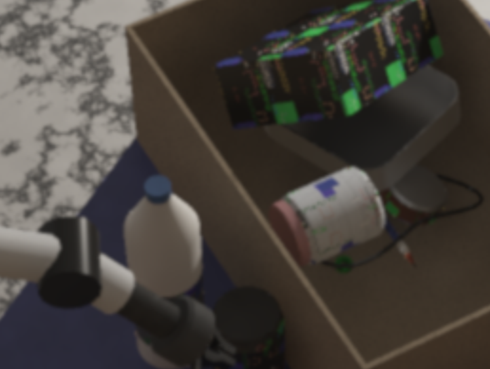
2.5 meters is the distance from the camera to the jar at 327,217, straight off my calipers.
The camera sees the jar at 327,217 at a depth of 2.5 meters.
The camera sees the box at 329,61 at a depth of 2.54 meters.
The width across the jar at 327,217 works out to 0.08 meters.
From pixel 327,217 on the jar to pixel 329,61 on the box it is 0.19 meters.
